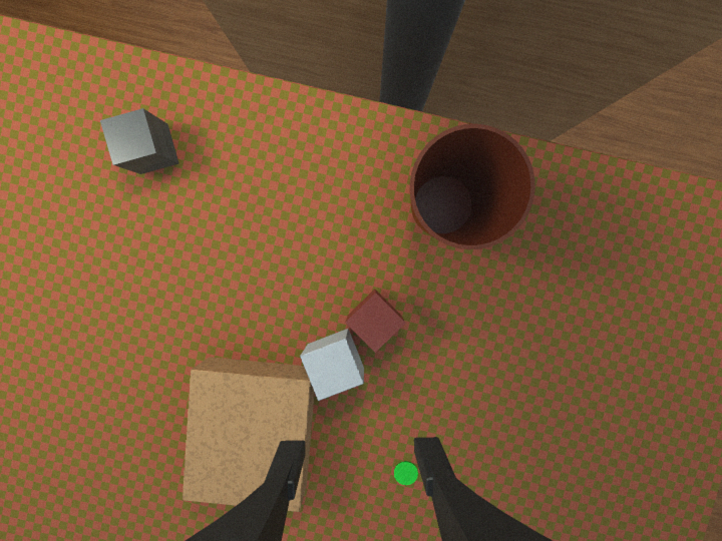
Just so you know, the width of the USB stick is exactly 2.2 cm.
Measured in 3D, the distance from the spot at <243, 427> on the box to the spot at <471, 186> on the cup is 30.6 cm.
